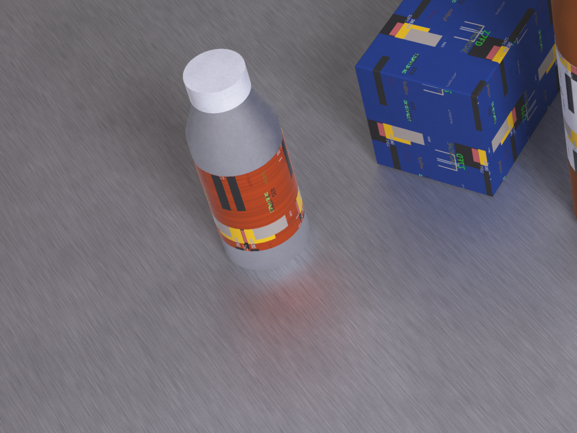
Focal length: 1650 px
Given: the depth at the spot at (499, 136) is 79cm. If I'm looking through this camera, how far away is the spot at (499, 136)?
It's 79cm.
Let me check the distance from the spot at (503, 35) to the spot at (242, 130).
I get 13.5cm.
